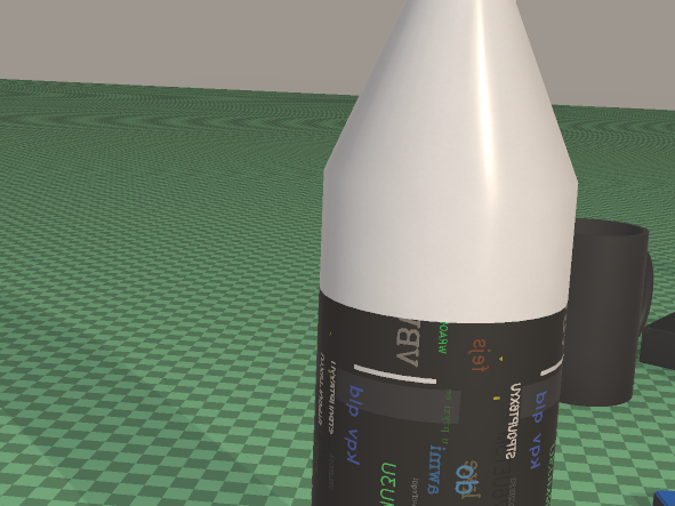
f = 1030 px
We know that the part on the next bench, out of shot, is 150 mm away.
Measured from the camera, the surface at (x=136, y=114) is 3064 mm away.
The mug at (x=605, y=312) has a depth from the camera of 656 mm.
